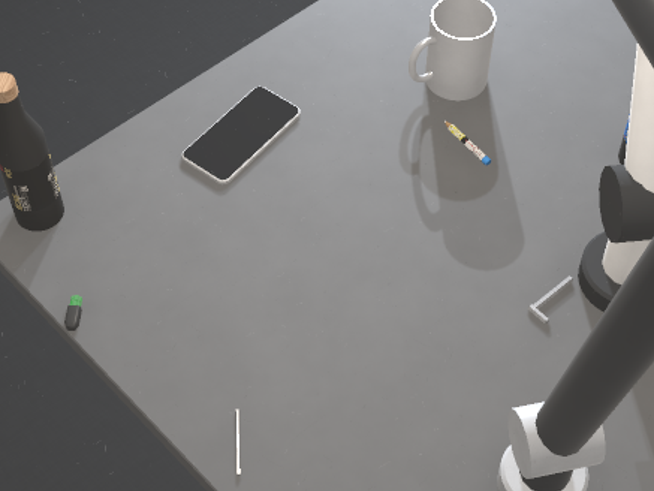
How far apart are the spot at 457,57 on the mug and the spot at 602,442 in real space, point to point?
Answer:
Estimated: 0.588 metres.
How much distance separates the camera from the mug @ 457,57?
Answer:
I'd say 1.614 metres.
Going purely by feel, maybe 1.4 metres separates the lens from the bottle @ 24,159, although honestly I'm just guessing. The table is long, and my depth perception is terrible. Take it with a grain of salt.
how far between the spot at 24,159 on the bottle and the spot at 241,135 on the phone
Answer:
The distance is about 0.304 metres.
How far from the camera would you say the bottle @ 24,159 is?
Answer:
Estimated at 1.441 metres.
